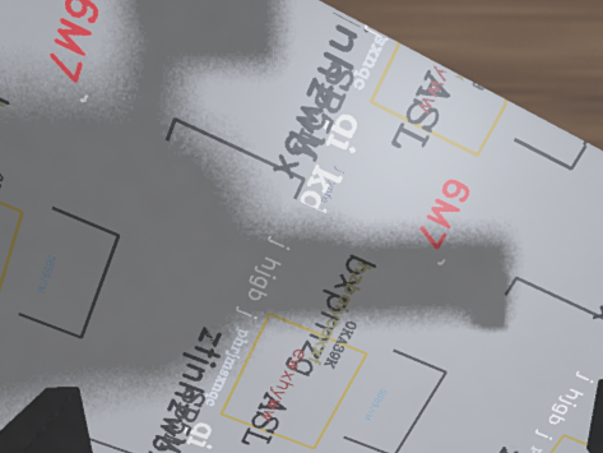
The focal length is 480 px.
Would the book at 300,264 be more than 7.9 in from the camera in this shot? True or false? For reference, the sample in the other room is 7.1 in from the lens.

false

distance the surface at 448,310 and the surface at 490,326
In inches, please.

about 0.6 in

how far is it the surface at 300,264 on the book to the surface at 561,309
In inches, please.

about 3.1 in

